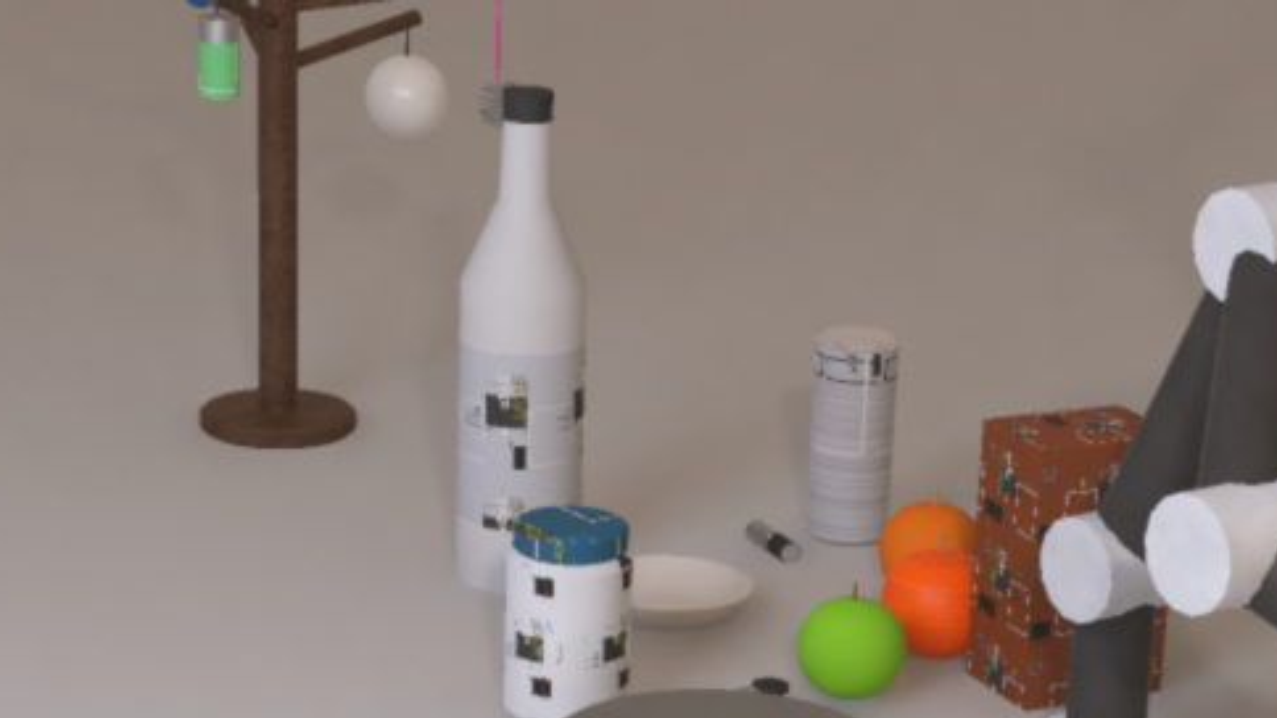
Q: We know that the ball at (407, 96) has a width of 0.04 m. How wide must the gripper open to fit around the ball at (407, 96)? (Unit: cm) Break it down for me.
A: Physical size ~ 4.0 cm (from the question)
Answer: 4.0 cm
